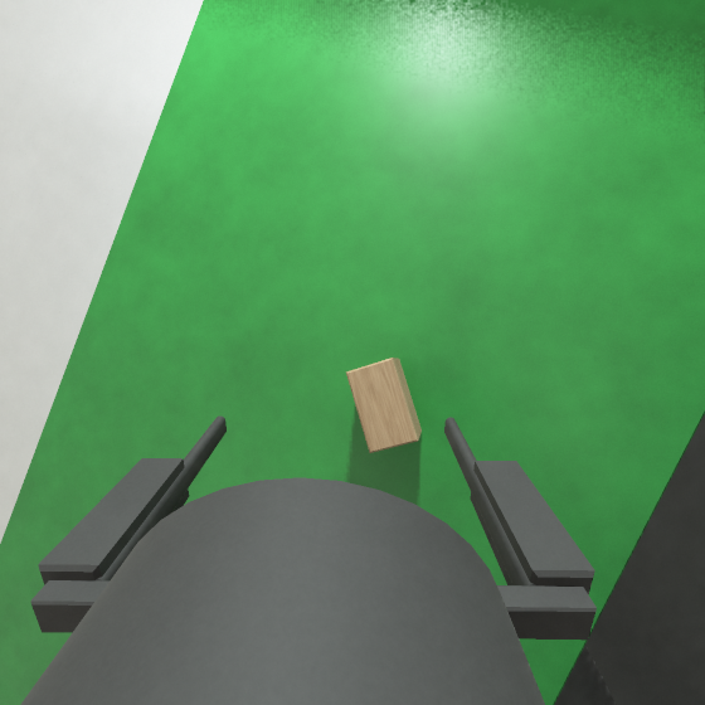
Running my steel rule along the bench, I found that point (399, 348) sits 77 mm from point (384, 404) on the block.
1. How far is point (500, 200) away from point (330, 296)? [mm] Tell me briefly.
197 mm
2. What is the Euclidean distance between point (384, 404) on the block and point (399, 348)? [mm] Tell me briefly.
77 mm
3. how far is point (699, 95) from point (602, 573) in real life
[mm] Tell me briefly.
I get 435 mm.
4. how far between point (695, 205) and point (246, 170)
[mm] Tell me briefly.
It comes to 453 mm.
